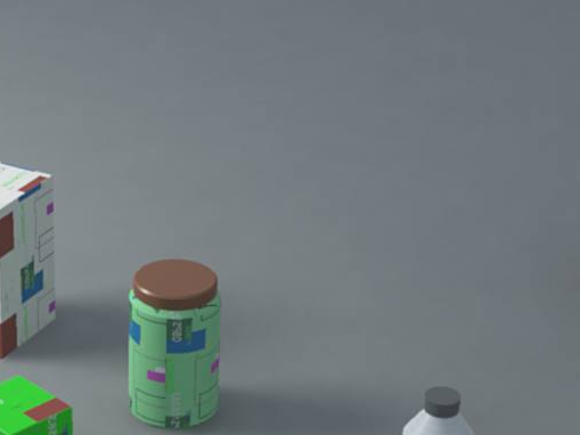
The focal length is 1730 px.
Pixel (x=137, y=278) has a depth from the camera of 158 centimeters.
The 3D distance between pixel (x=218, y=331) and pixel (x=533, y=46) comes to 116 centimeters.
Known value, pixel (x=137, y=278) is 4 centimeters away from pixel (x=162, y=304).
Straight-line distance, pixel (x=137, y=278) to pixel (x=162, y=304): 4 centimeters.
